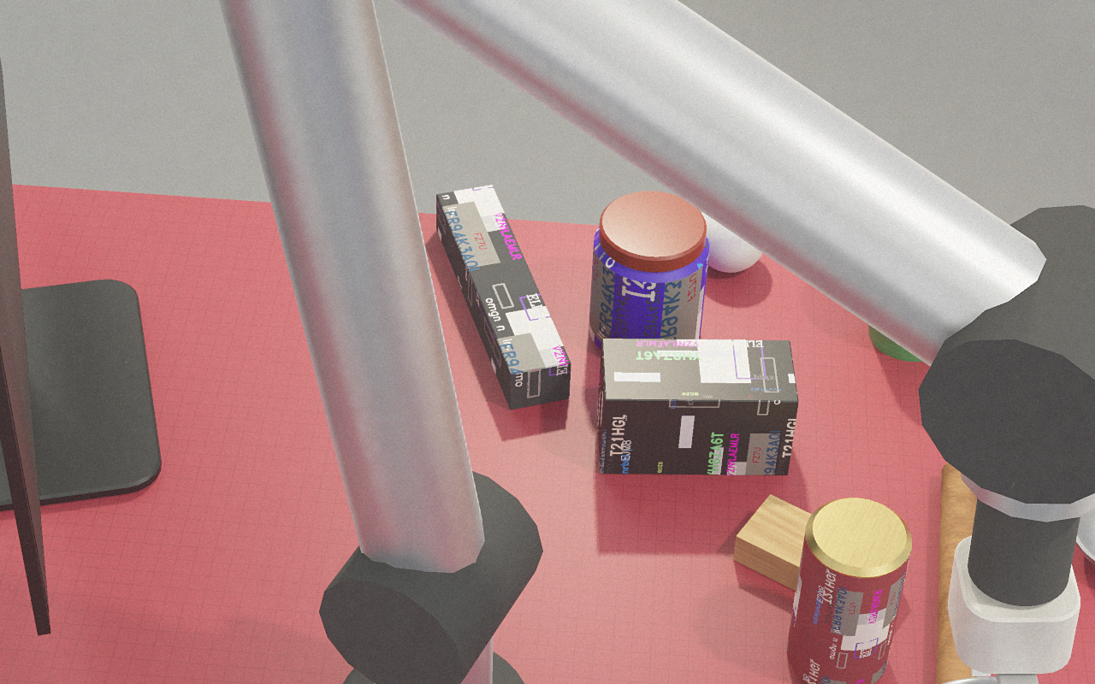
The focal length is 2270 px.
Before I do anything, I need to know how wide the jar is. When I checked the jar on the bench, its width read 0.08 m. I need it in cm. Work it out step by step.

Physical size ≈ 8.0 cm (given)
There's nothing to calculate: the width is 8.0 cm.
